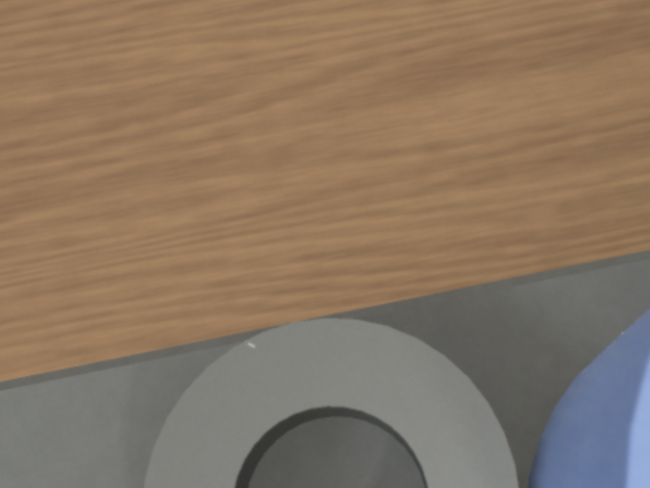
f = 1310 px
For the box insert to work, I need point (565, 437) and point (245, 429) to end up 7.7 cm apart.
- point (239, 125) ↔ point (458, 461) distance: 86.9 cm.
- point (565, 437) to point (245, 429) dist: 5.6 cm.
